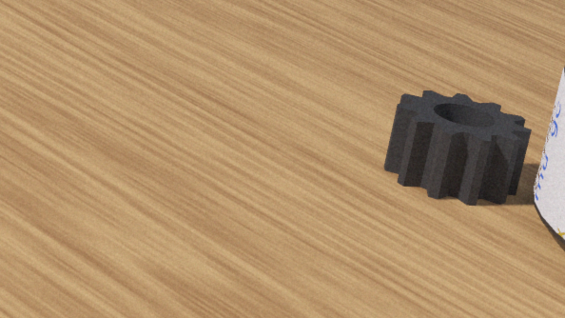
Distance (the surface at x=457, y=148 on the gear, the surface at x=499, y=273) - 3.6cm
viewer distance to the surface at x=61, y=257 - 29.6cm
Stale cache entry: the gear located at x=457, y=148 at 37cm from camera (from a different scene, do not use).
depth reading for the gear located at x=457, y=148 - 35cm
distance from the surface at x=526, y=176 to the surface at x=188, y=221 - 8.7cm
